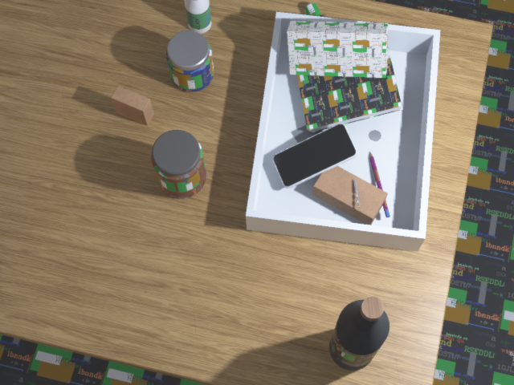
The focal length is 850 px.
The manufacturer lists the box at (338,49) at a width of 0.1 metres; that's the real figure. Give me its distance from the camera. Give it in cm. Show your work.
Real size = 10.0 cm (as stated)
Edge pixels: (336, 75), (337, 22)
Size in pixels = √((337 − 336)² + (75 − 22)²) = 53 px
Distance = focal length × real size / size in pixels = 850 × 10.0 / 53 = 160.4 cm
